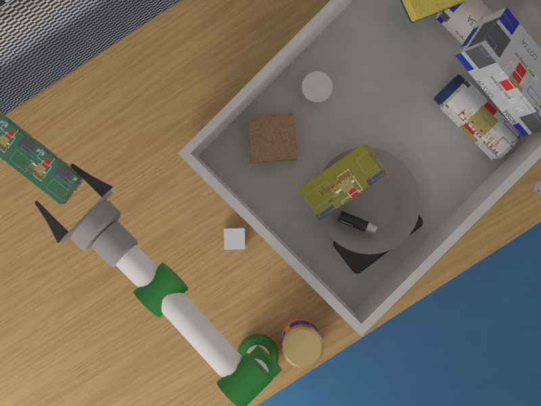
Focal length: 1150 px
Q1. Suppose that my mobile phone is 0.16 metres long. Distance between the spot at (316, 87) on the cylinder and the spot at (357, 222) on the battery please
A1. 0.23 metres

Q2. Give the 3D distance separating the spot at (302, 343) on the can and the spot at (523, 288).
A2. 1.04 metres

